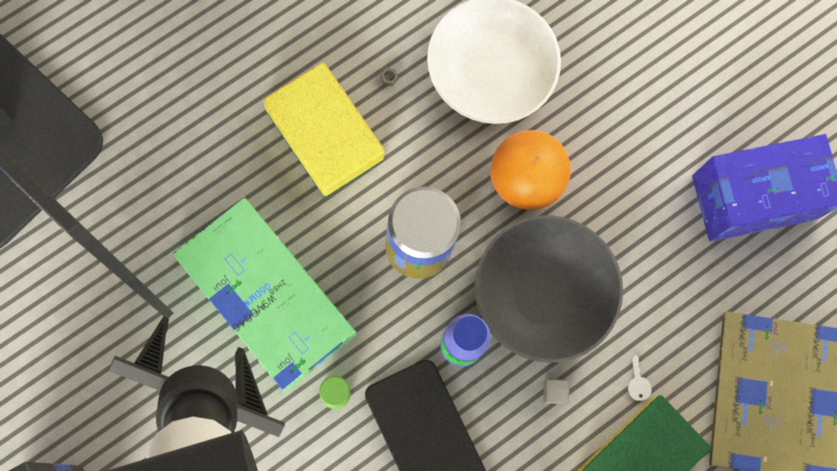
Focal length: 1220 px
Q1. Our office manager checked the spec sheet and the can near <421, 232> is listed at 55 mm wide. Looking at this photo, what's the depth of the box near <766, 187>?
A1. 1004 mm.

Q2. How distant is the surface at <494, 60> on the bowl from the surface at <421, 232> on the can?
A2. It comes to 215 mm.

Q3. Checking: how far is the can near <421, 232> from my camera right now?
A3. It's 943 mm away.

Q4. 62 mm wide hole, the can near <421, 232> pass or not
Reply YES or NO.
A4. YES

